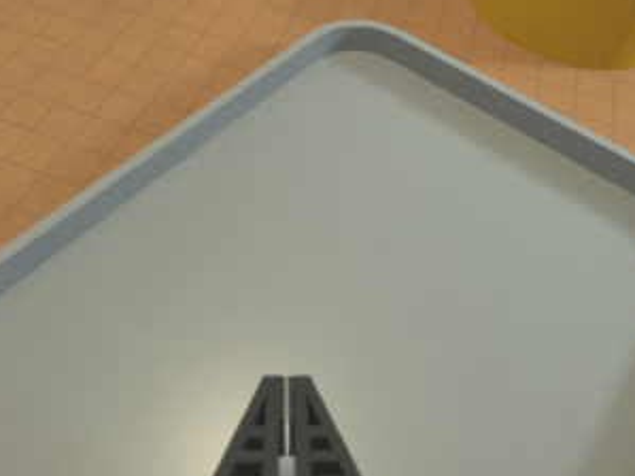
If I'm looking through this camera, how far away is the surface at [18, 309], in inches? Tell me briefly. Depth: 7.9 in.
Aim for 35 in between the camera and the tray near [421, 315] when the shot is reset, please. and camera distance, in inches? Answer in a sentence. The tray near [421, 315] sits about 8.5 in away.
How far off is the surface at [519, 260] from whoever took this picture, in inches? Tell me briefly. Maybe 9.2 in.
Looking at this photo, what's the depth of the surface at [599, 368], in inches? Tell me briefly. Roughly 8.4 in from the viewpoint.
